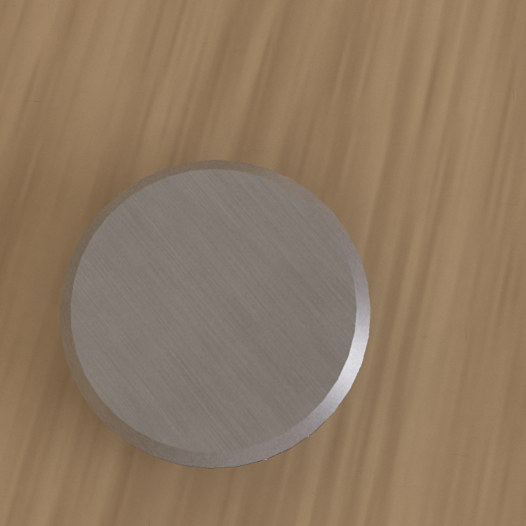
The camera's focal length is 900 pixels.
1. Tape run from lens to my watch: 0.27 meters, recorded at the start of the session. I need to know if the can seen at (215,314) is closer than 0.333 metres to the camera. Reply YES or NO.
YES
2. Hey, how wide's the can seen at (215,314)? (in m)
0.084 metres
